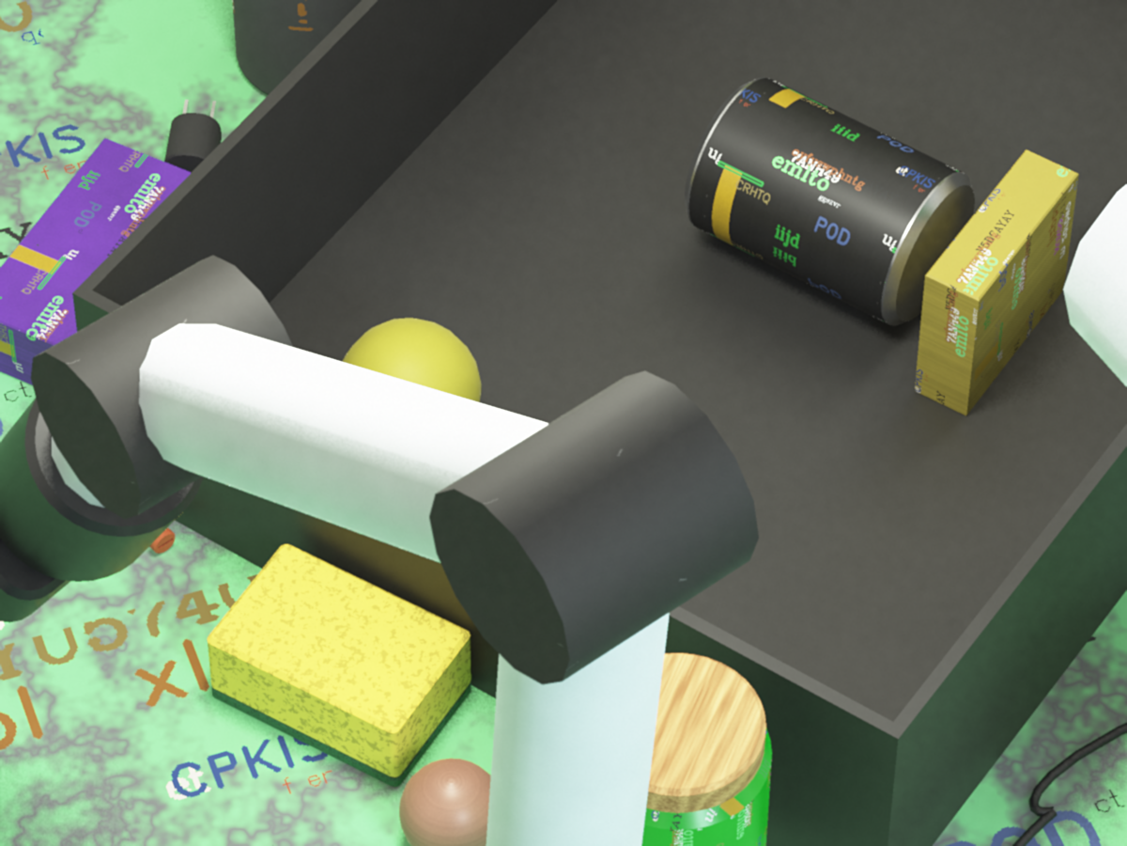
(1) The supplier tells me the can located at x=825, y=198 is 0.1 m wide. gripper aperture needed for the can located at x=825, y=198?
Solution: 0.1 m
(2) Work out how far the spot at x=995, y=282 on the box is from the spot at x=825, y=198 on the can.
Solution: 0.12 m
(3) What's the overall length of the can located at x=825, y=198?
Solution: 0.16 m
